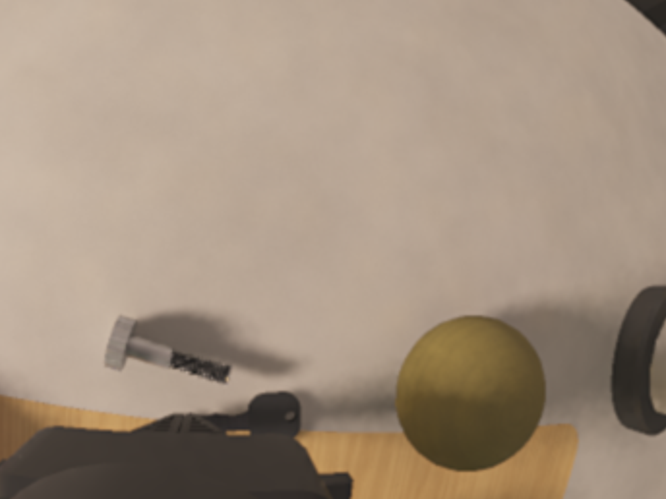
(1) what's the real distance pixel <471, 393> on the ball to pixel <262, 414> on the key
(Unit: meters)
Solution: ~0.076 m
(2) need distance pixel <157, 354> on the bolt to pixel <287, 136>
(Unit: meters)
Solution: ~0.095 m
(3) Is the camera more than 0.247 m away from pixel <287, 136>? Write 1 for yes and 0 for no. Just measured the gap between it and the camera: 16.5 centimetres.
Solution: 0
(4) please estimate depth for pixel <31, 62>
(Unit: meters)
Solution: ~0.136 m
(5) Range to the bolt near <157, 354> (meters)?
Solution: ~0.133 m
